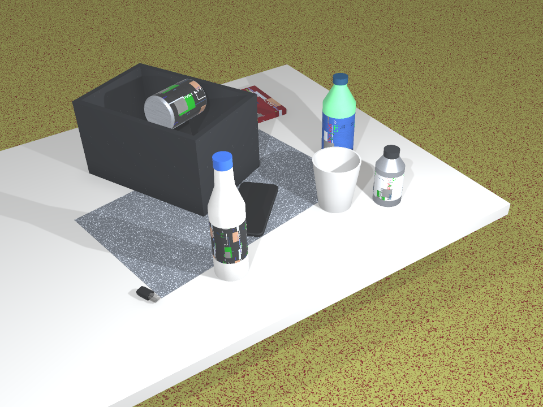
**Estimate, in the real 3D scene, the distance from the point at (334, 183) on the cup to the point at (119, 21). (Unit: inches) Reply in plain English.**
roughly 124.5 inches

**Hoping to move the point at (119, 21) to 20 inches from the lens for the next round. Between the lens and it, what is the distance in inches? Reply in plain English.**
Roughly 154.3 inches from the viewpoint.

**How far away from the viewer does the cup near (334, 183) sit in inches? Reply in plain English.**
I'd estimate 45.3 inches.

